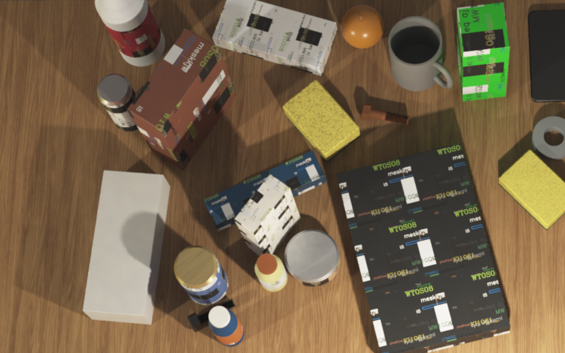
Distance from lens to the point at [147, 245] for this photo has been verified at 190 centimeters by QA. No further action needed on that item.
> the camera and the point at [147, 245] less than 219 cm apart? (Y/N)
Y.
